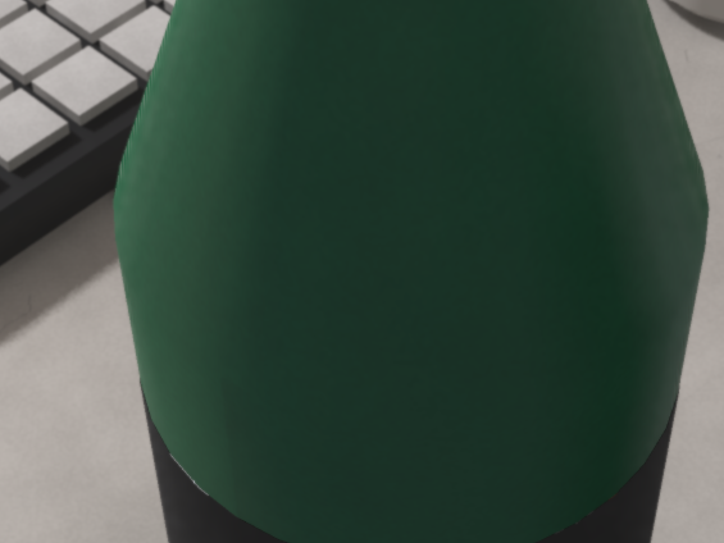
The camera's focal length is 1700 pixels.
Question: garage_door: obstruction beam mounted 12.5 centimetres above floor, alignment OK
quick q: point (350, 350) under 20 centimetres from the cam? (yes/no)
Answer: Yes

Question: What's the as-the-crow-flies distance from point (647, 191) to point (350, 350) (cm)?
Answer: ~3 centimetres

